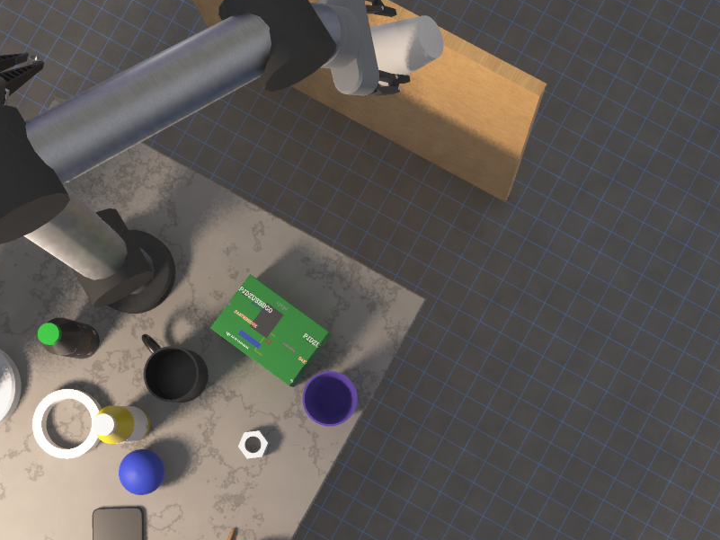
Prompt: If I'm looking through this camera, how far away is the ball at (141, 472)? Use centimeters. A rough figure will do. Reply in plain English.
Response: It's about 185 cm away.

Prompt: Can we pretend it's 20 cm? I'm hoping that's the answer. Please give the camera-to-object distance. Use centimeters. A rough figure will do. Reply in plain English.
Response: 185 cm or so.

